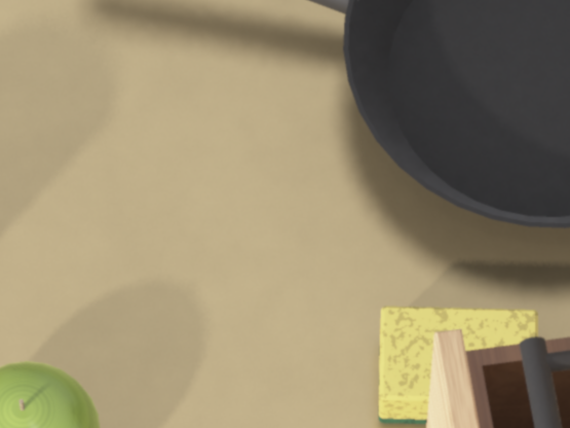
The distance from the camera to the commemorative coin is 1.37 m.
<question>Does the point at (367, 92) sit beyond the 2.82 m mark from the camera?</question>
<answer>No.</answer>
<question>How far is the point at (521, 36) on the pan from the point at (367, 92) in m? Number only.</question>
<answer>0.11</answer>
